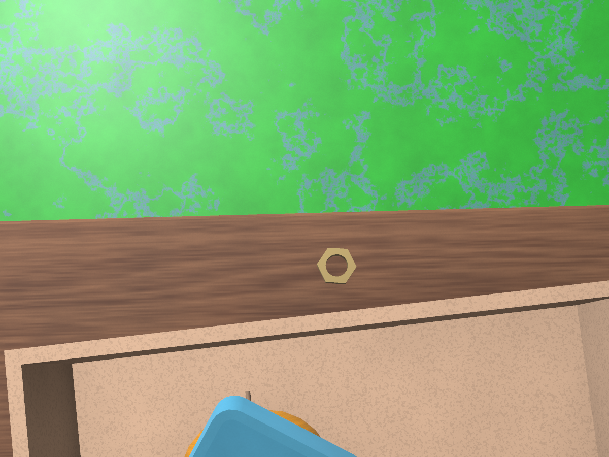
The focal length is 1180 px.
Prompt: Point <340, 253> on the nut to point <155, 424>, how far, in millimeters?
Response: 140

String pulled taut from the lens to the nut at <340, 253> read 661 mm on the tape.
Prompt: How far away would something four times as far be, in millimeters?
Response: 2644

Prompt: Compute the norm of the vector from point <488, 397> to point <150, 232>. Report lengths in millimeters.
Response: 212

